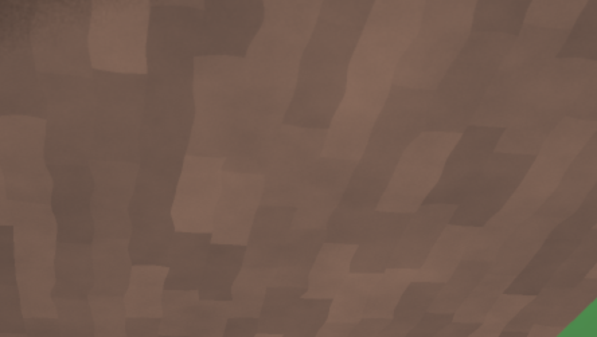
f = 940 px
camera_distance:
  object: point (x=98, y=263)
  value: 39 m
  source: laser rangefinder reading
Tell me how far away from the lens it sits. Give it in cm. I think there's been a mix-up: it looks like 39 cm, not 39 m.
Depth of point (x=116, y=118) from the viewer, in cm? 30.8 cm
